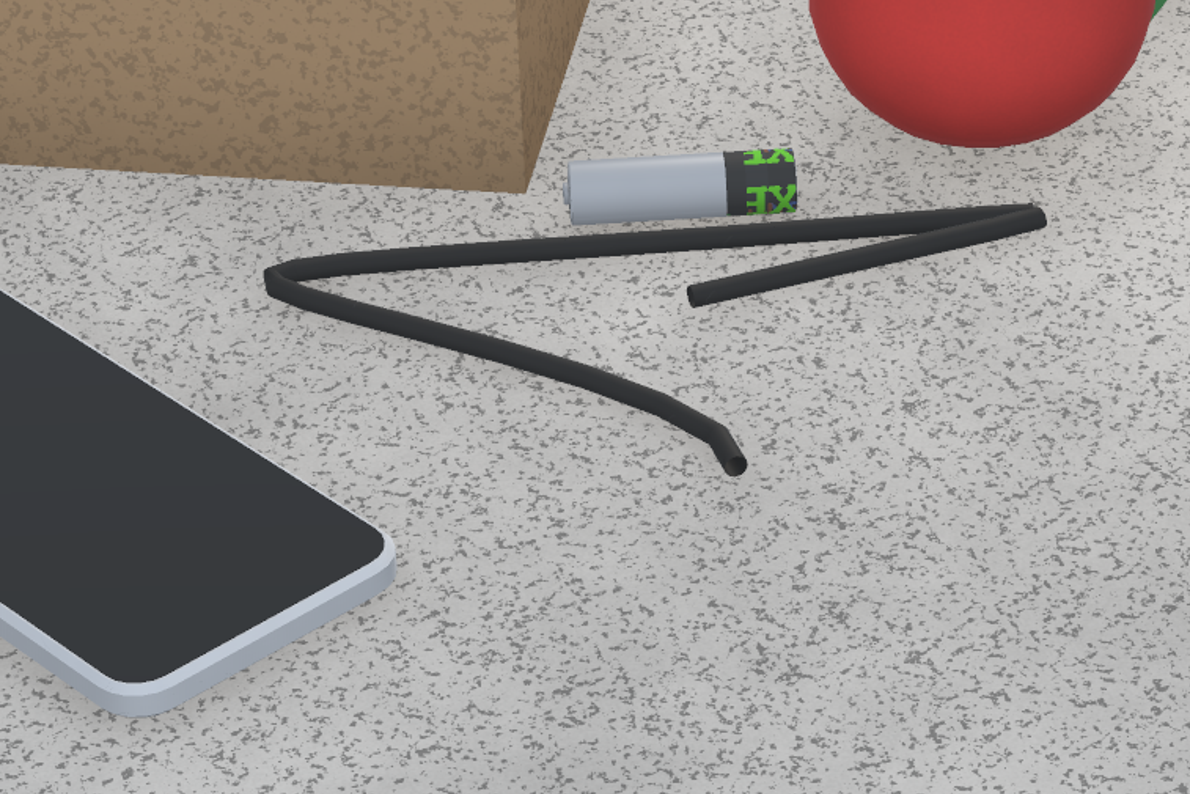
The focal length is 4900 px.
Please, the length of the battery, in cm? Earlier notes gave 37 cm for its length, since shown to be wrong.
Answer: 5.1
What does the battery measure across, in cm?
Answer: 1.4
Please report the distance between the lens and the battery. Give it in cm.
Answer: 107.4
